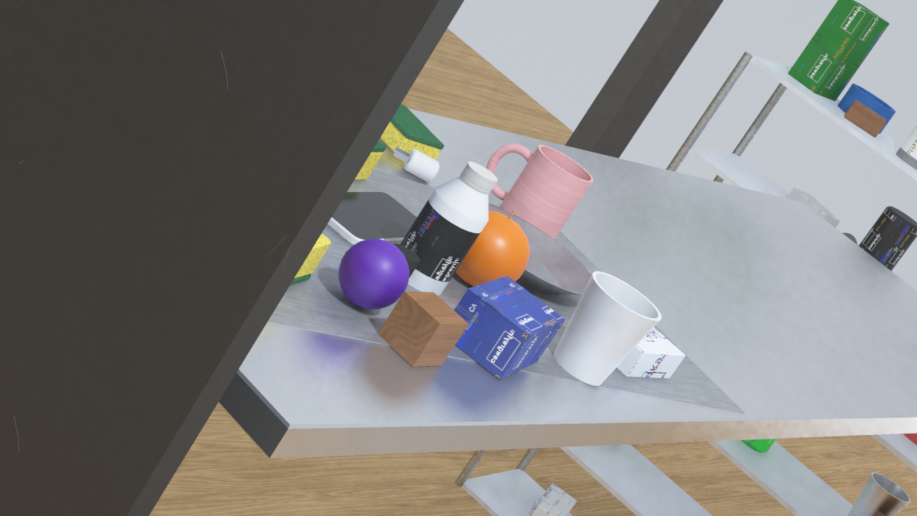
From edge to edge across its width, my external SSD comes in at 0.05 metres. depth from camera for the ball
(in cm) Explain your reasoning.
Actual span ≈ 5.6 cm
Edges: (348, 298), (398, 248)
Apparent span = √((398 - 348)² + (298 - 248)²) = 71 px
Focal length ≈ 1720 px
Depth = focal length × actual span / apparent span = 1720 × 5.6 / 71 = 135.7 cm
